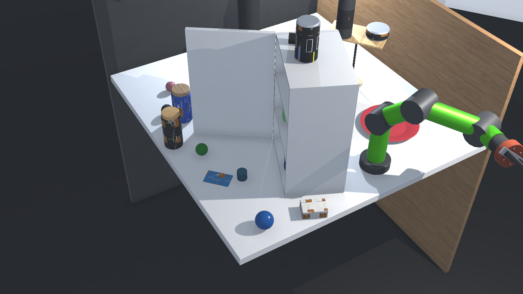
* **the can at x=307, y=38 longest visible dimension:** 0.13 metres
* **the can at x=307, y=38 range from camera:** 1.65 metres
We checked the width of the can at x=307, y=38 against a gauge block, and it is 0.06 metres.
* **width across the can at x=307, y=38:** 0.06 metres
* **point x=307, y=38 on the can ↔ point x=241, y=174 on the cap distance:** 0.48 metres
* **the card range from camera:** 1.85 metres
